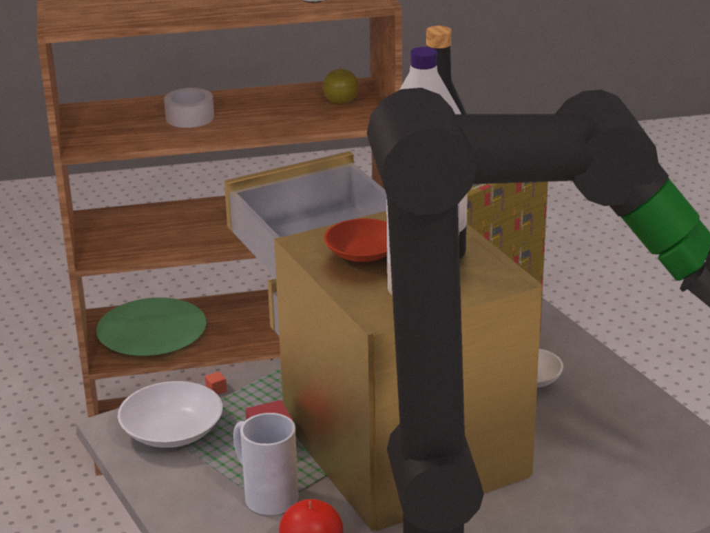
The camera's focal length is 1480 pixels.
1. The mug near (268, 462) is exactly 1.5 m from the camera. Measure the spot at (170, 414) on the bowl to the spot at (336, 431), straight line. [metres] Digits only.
0.25
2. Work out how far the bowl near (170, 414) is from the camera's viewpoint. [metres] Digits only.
1.69
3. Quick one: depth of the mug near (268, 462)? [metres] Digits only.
1.5
